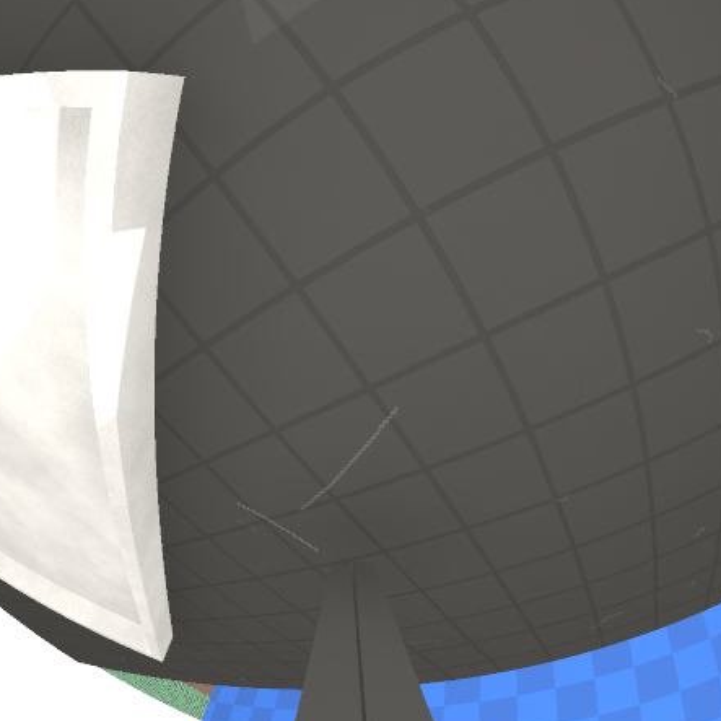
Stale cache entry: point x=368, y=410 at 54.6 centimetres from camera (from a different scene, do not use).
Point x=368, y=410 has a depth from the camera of 10.5 centimetres.
